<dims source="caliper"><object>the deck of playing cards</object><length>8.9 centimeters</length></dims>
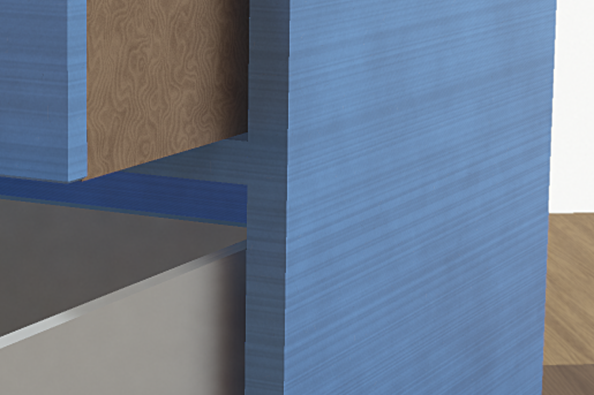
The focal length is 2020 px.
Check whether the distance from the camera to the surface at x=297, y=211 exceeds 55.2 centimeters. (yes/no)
yes
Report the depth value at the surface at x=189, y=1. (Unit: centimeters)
Looks like 74.6 centimeters.
